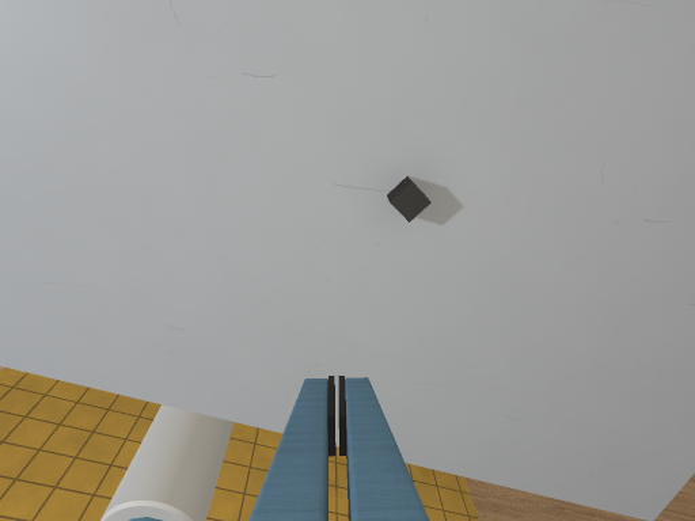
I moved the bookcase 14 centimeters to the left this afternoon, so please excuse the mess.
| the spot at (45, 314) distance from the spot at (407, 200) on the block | 28.2 centimeters |
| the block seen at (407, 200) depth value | 28.2 centimeters |
